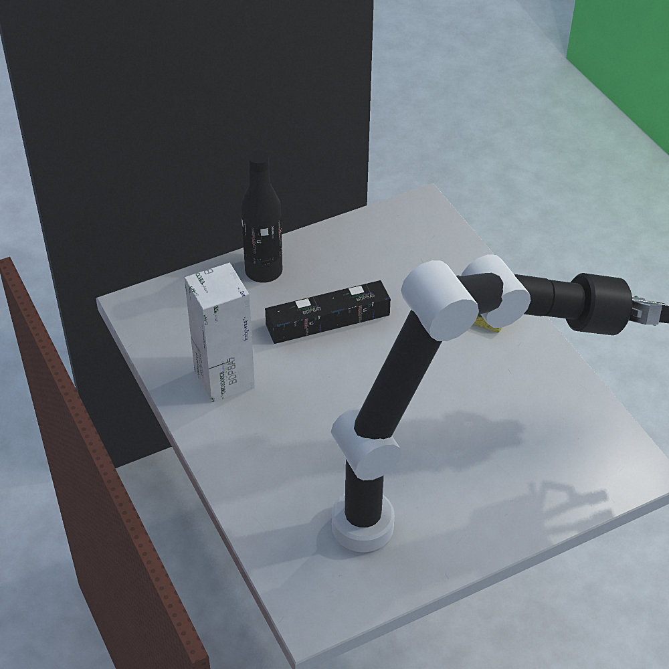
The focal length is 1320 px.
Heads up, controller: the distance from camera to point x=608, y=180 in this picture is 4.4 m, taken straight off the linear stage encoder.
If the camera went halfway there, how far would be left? 2.2 m
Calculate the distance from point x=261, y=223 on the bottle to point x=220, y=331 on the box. 0.31 m
